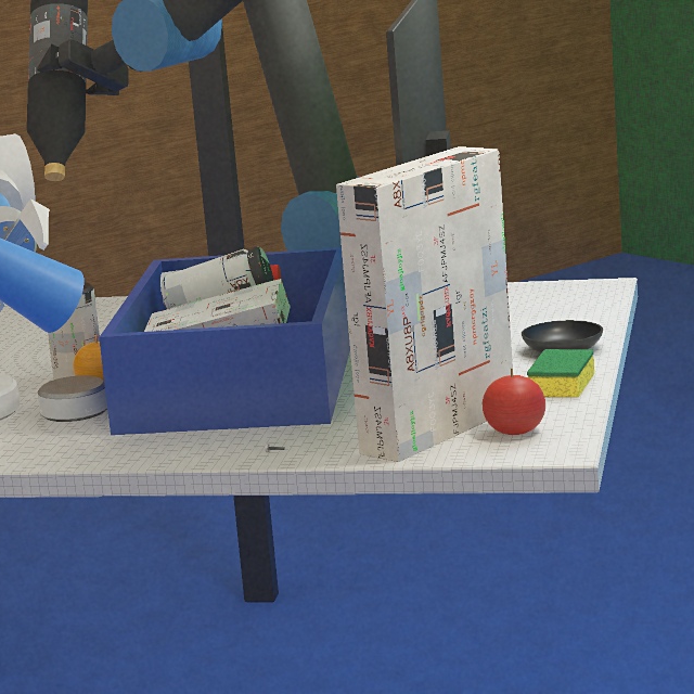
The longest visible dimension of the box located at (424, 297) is 0.31 metres.
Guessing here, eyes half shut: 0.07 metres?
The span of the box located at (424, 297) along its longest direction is 0.31 metres.
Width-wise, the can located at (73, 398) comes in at 0.08 metres.
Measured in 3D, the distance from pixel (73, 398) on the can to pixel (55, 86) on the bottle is 0.74 metres.
